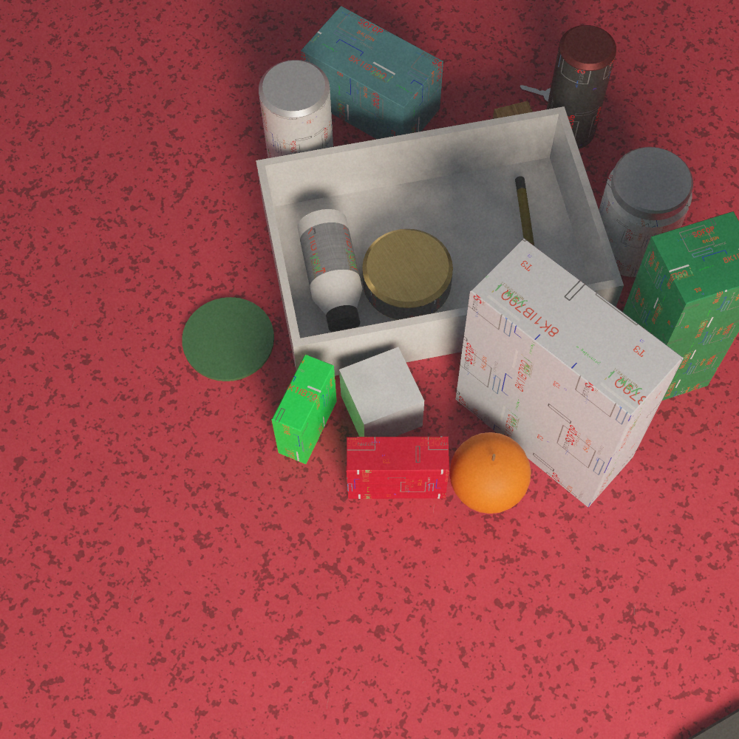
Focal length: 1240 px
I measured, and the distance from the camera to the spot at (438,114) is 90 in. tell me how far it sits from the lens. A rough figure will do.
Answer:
90 in.
